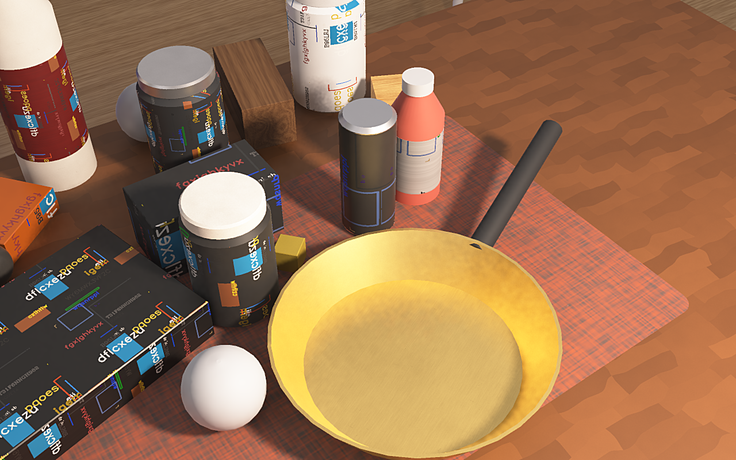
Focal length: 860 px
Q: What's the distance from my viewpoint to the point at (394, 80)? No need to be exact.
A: 0.96 metres.
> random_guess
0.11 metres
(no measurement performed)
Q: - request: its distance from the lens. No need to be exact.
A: Roughly 0.96 metres from the viewpoint.
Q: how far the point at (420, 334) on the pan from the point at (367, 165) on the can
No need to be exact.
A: approx 0.16 metres
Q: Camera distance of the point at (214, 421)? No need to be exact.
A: Roughly 0.65 metres from the viewpoint.
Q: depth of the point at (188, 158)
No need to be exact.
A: 0.86 metres, roughly.
